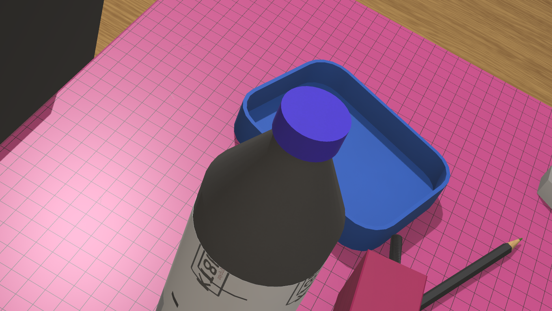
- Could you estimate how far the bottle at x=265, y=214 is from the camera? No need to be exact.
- 14 inches.
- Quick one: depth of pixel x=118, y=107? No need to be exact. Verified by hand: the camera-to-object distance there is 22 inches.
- 22 inches.
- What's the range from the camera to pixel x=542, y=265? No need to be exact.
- 23 inches.
